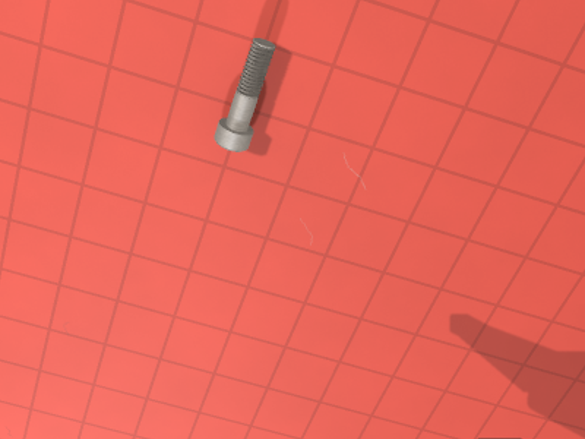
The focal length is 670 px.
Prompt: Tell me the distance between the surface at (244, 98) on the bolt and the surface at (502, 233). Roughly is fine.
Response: 14 cm

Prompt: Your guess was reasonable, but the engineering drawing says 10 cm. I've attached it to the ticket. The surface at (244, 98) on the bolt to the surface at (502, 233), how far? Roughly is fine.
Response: 10 cm

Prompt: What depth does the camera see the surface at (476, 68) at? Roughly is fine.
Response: 20 cm

